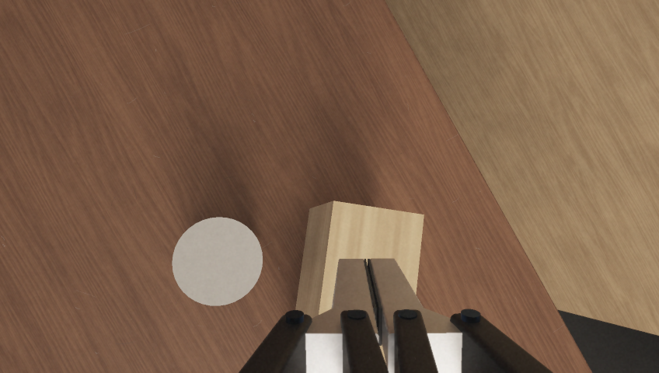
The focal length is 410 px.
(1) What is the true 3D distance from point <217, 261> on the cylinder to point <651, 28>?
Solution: 52.6 cm
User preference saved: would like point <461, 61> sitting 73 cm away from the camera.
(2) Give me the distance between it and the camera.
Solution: 75.2 cm
